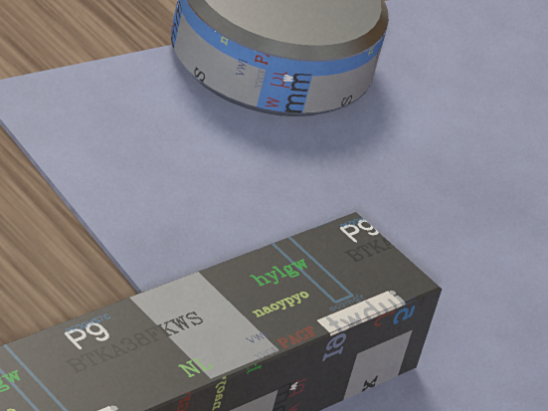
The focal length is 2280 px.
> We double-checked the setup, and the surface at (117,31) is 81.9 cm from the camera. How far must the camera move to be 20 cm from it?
61.9 cm
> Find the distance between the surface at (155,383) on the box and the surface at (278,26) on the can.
19.4 cm
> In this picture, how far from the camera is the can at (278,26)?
78.3 cm
